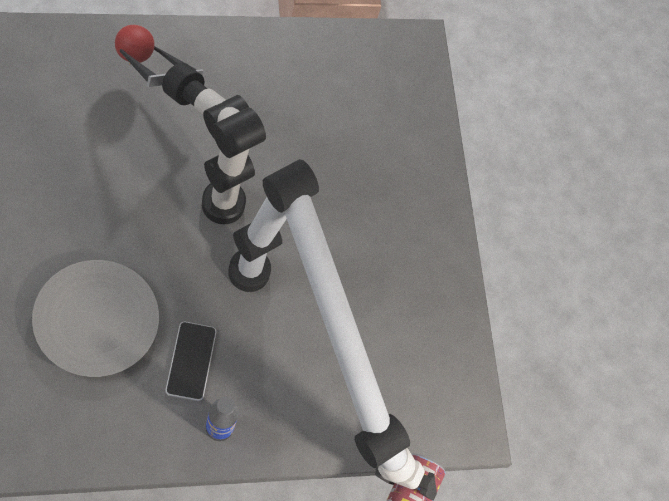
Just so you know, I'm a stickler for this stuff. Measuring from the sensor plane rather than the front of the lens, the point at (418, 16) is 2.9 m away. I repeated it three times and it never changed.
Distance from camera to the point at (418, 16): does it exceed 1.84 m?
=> Yes
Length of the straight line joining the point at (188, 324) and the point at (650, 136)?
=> Straight line: 1.56 m.
